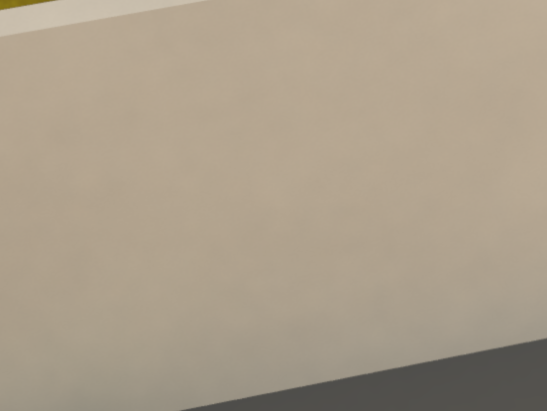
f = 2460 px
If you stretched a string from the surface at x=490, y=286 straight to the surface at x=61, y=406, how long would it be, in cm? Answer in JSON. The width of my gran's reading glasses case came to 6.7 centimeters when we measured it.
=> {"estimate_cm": 12.5}
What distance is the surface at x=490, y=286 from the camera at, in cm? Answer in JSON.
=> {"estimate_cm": 69.1}
